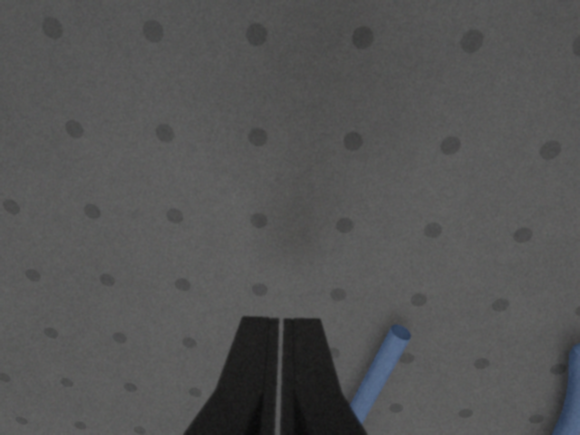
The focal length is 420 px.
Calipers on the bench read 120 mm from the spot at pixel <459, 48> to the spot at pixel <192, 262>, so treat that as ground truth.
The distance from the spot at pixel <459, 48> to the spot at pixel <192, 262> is 120 mm.
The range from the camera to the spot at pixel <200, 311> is 180 mm.
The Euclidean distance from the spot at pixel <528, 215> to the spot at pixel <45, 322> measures 203 mm.
